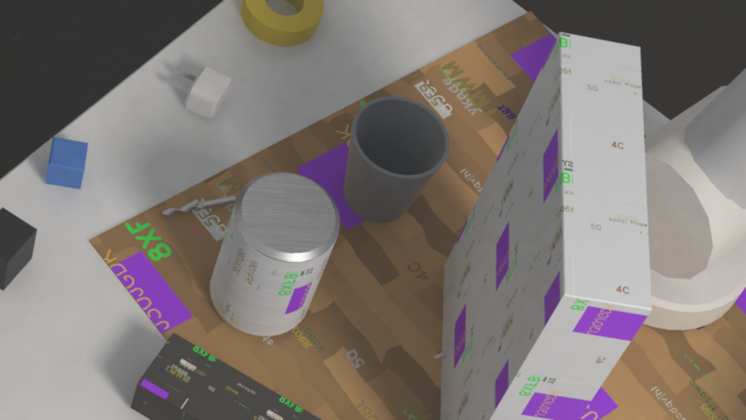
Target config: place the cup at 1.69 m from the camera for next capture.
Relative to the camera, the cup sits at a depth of 1.56 m.
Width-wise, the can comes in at 0.07 m.
